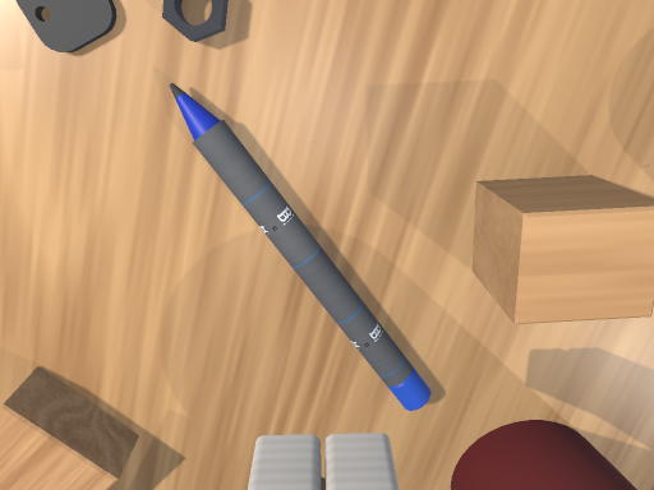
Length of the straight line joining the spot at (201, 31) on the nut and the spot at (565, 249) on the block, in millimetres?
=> 114 mm.
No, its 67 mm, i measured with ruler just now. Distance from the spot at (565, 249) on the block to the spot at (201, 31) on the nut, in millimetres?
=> 67 mm.
